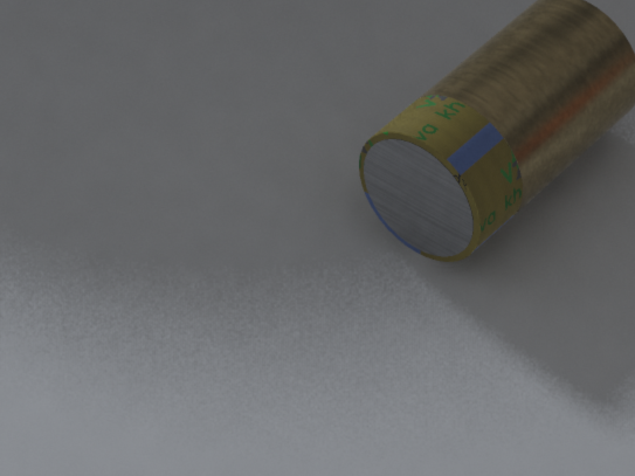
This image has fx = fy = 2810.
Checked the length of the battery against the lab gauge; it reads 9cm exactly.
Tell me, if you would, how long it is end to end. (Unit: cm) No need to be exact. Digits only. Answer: 9
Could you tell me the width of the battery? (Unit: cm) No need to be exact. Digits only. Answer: 4
